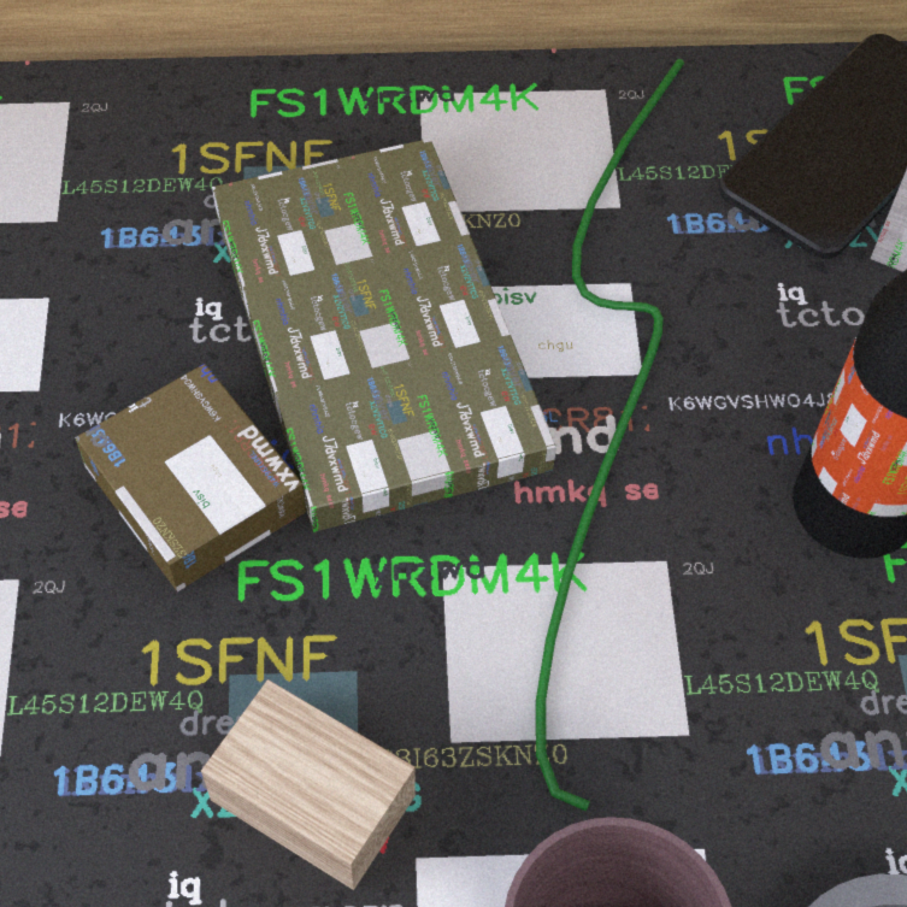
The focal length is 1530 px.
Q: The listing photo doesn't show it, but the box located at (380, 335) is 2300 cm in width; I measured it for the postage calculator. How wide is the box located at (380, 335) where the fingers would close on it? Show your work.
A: 2300 cm can't be right, so I'll go by the picture.
Depth ~ 75.5 cm
Edges: (262, 365), (493, 295)
Size in pixels = sqrt((493 - 262)**2 + (365 - 295)**2) = 241 px
True size = depth * size in pixels / focal length = 75.5 * 241 / 1530 = 11.9 cm
